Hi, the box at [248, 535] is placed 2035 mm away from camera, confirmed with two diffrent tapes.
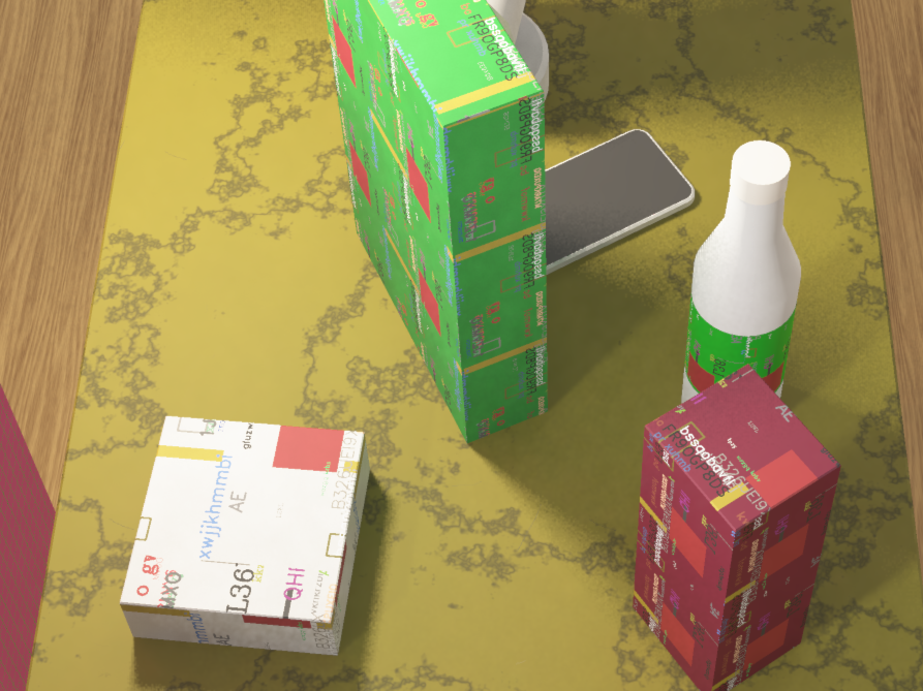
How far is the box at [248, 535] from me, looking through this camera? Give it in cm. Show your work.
Distance from the camera ≈ 203.5 cm (from the question)
There's nothing to calculate: the depth is 203.5 cm.
